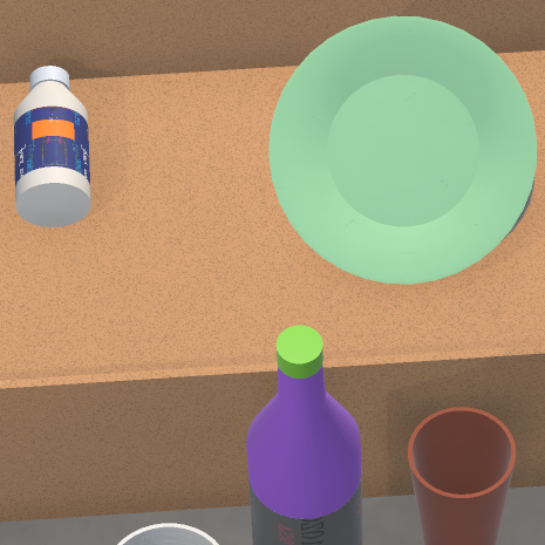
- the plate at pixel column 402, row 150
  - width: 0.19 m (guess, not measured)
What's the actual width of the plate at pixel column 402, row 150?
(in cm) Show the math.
Depth: about 288.9 cm
Opposite edges: (270, 150), (536, 150)
Size in the image = 536 - 270 = 266 px
Focal length: about 3920 px
True size = depth * size in the image / focal length = 288.9 * 266 / 3920 = 19.6 cm
